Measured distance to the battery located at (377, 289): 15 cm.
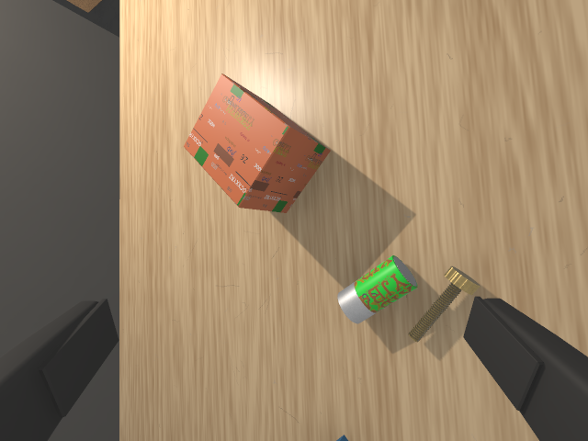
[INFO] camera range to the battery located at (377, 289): 15 cm
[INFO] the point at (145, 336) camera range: 28.4 cm
